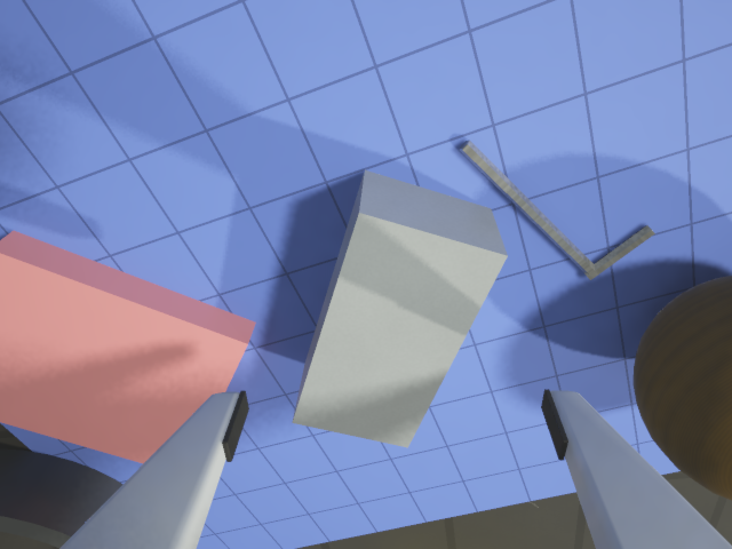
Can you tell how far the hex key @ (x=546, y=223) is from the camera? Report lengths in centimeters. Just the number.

12.9

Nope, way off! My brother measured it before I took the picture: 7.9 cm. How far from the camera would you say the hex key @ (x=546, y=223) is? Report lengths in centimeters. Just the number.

7.9

